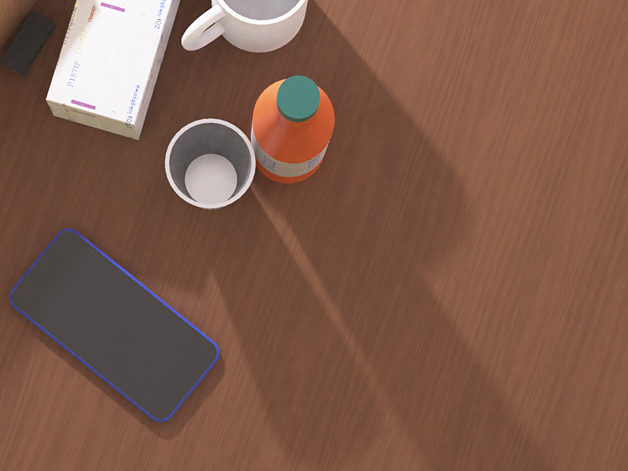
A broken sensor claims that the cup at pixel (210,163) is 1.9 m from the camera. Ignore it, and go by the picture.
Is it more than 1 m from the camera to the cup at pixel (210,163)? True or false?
True
